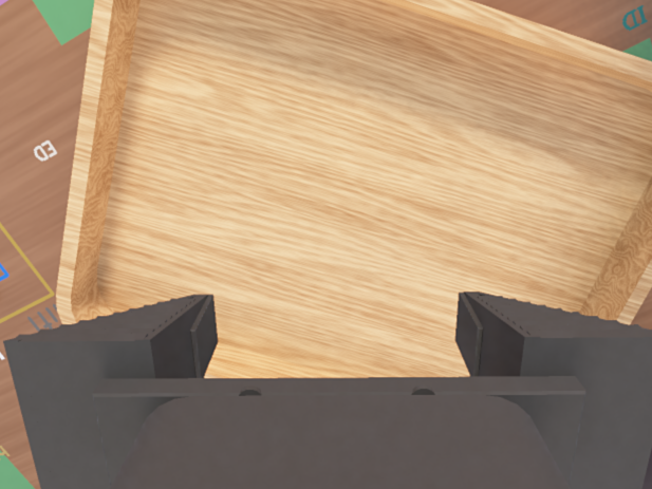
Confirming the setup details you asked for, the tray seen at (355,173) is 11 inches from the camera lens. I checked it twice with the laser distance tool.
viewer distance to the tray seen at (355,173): 11 inches
